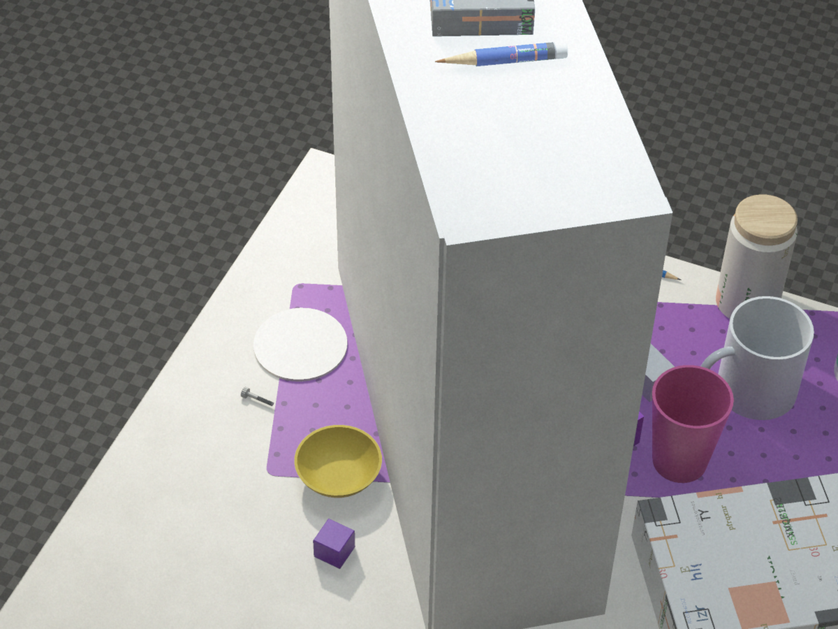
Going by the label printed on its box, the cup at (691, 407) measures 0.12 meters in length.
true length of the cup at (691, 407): 0.12 meters
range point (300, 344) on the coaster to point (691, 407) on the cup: 0.42 meters
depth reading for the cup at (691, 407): 1.79 meters
